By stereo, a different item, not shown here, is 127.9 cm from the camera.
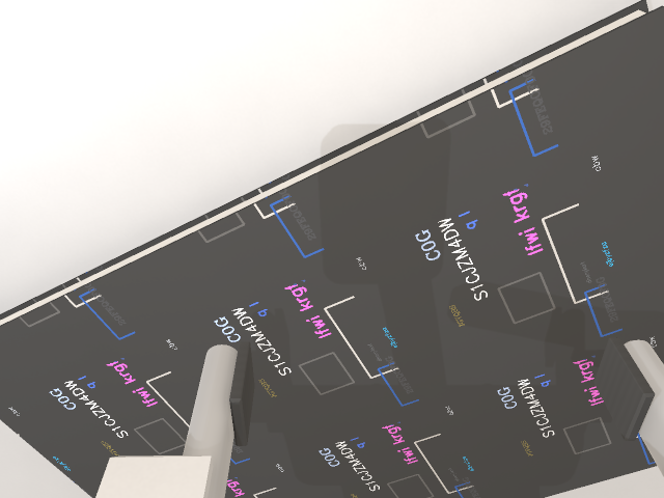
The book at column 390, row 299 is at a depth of 17.1 cm.
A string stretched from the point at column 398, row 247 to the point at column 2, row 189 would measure 11.4 cm.
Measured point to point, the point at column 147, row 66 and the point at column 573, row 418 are 17.1 cm apart.
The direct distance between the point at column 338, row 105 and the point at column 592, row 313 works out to 9.7 cm.
